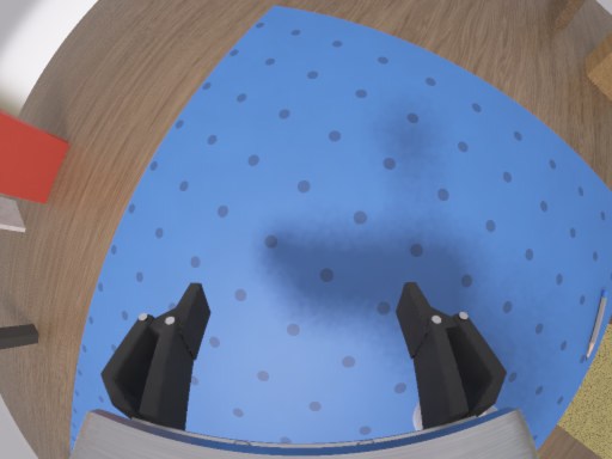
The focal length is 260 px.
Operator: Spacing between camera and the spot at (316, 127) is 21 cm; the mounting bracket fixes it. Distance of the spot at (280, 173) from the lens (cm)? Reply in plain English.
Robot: It's 20.9 cm away.
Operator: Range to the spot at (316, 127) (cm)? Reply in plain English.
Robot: You said it's 21 cm.
